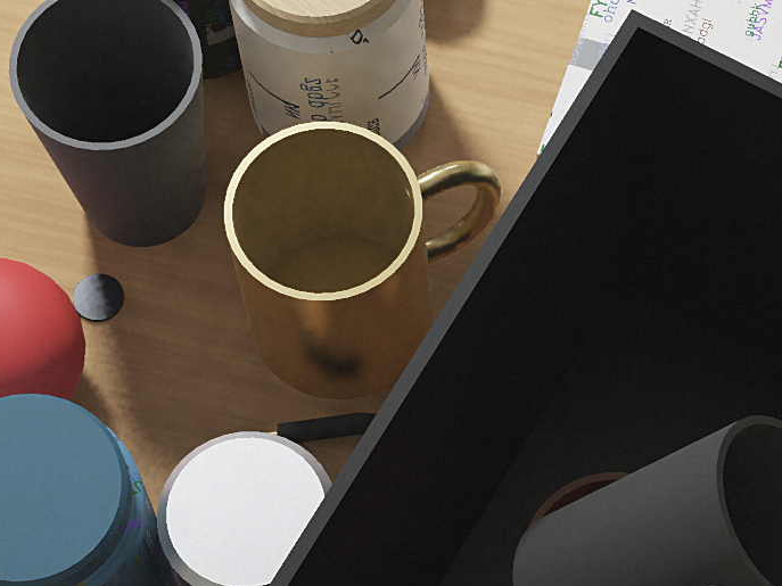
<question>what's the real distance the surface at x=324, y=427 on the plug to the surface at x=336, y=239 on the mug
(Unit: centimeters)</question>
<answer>8.7</answer>
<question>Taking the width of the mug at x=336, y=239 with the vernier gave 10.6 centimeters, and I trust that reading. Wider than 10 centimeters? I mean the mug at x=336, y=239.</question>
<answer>yes</answer>
